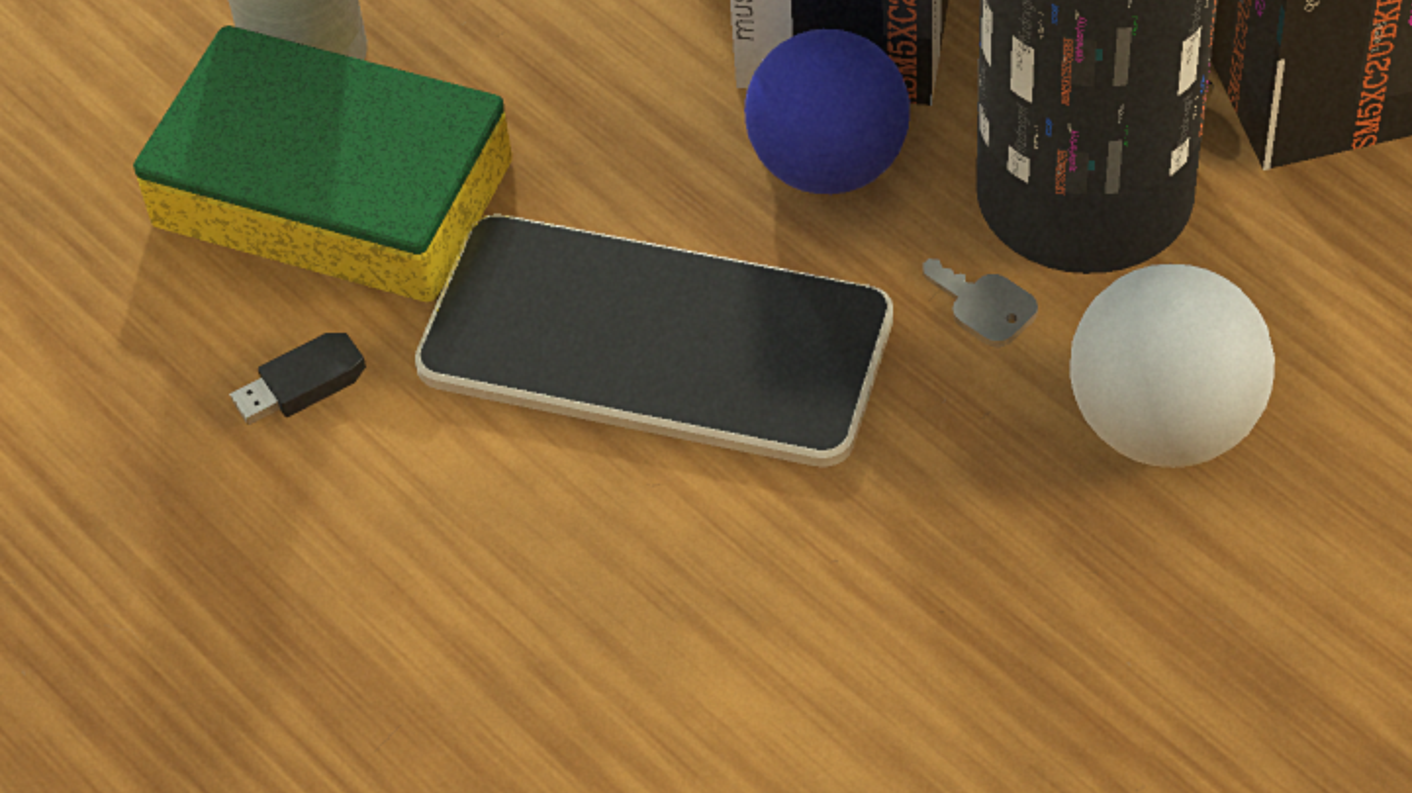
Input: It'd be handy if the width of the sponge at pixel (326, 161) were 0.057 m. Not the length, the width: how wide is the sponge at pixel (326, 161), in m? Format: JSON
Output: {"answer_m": 0.077}
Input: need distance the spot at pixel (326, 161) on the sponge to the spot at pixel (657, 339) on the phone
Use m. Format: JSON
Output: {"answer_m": 0.129}
